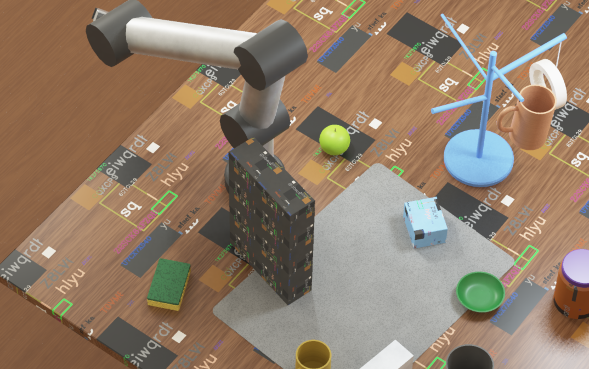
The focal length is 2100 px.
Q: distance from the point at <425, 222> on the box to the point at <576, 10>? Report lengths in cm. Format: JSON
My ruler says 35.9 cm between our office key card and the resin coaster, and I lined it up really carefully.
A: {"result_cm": 71}
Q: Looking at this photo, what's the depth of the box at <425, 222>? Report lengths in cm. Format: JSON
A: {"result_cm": 417}
